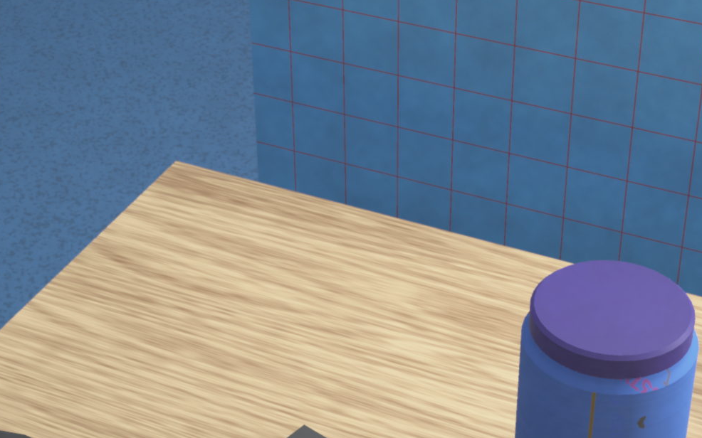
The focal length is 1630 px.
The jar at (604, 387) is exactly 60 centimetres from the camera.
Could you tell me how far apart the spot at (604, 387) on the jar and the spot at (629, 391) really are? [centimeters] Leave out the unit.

1

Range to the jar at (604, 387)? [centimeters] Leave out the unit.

60

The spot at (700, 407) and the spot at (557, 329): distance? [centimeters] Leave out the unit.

15

